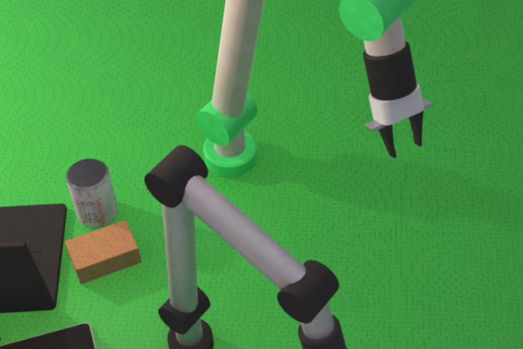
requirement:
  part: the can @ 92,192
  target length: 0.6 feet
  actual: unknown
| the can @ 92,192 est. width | 0.2 feet |
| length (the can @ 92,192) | 0.4 feet |
